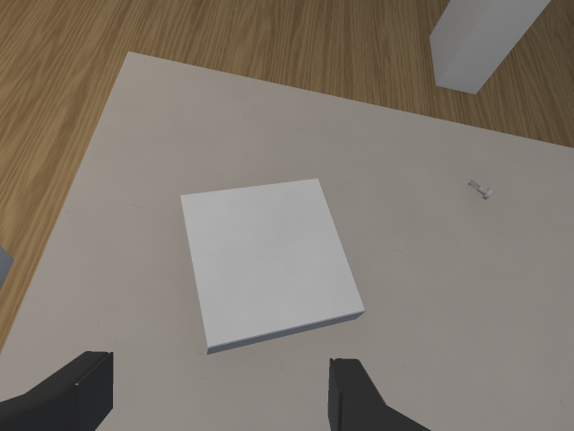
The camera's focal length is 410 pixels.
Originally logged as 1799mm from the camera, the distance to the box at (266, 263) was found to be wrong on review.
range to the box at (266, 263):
302mm
